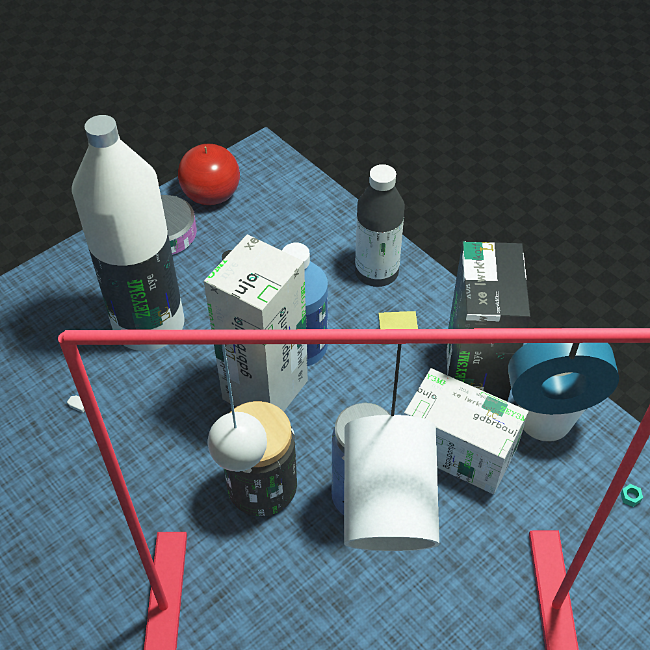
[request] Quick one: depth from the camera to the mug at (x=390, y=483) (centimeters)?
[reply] Looks like 63.7 centimetres.
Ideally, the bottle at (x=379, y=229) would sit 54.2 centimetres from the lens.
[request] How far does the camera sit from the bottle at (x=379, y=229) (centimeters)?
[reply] It's roughly 111.3 centimetres from the lens.
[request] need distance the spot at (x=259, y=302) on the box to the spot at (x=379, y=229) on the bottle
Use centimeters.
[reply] approx 25.8 centimetres
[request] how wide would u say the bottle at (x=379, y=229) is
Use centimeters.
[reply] 5.4 centimetres or so.
